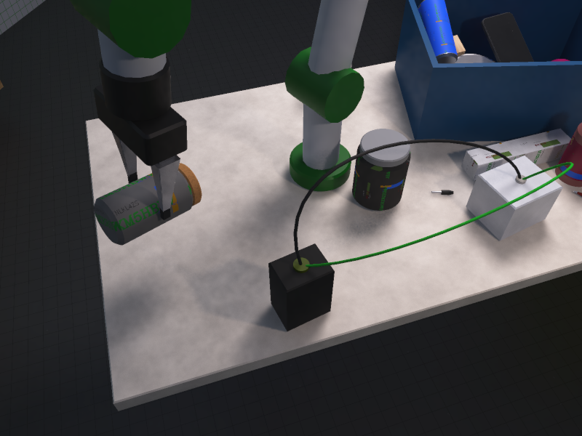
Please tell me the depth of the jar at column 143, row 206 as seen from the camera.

approximately 675 mm

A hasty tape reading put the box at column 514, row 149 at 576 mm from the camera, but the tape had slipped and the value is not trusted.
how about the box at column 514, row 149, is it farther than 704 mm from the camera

yes

